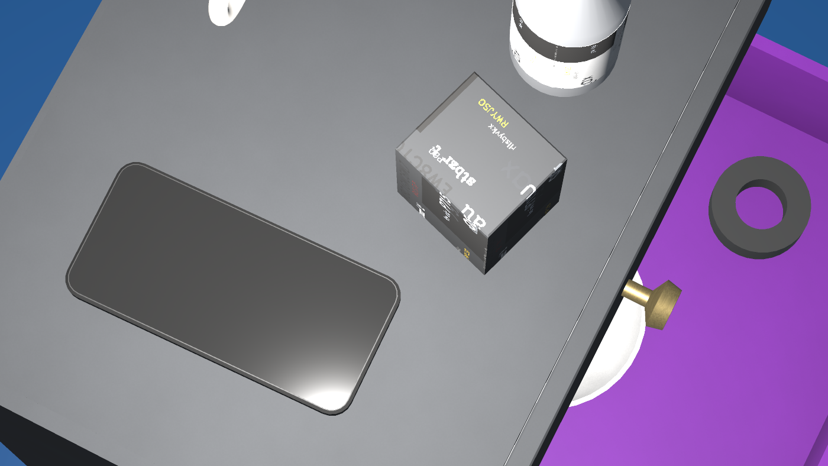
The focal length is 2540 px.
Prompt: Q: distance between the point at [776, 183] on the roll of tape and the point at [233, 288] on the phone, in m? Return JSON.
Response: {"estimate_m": 0.44}

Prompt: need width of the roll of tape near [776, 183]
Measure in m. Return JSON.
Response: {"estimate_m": 0.06}

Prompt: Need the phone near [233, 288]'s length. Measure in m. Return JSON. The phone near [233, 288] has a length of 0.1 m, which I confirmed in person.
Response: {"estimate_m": 0.1}

